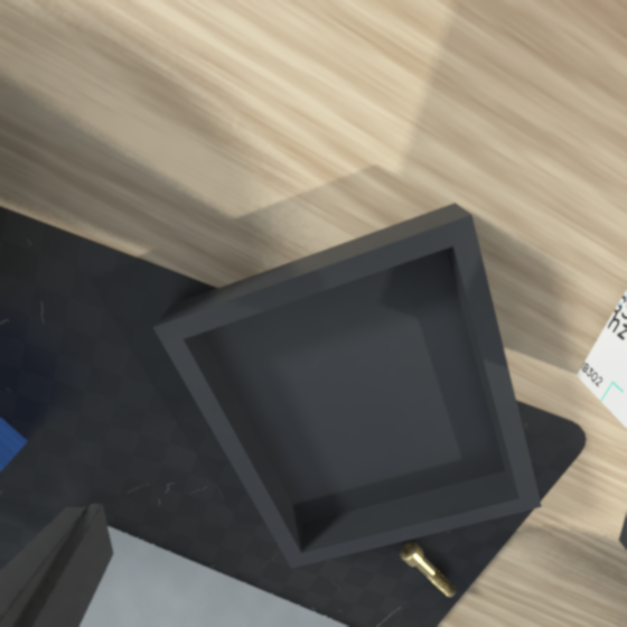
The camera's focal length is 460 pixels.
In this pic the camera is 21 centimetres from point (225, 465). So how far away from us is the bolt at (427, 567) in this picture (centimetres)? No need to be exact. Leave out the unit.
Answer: 22
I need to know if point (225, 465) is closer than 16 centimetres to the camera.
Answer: no
